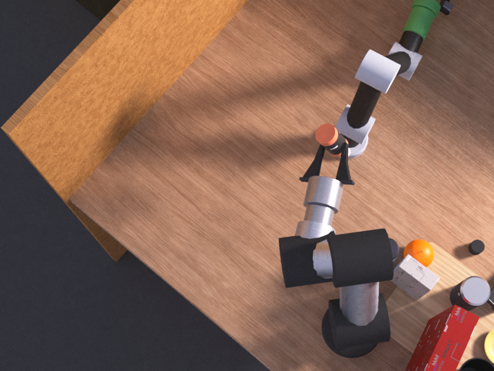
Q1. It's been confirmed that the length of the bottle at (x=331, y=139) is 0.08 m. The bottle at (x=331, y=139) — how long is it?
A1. 0.08 m

